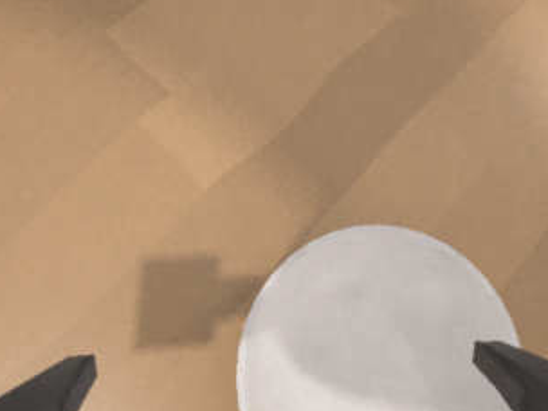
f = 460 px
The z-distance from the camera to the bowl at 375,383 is 200 mm.
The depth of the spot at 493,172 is 245 mm.
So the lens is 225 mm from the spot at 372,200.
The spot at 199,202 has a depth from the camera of 207 mm.
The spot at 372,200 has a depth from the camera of 225 mm.
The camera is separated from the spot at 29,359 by 176 mm.
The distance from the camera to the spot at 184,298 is 195 mm.
